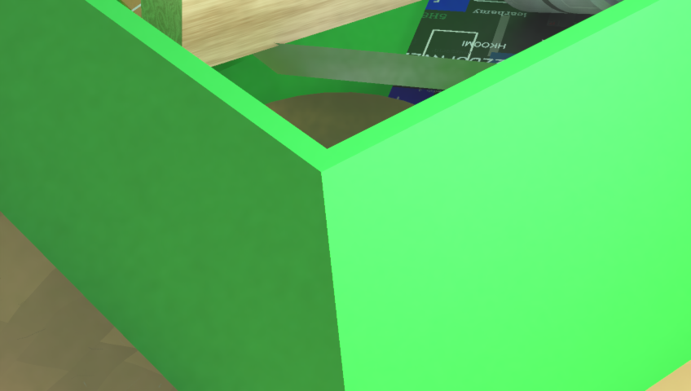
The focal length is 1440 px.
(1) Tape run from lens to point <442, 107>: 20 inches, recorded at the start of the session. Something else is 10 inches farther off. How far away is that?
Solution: 30 inches
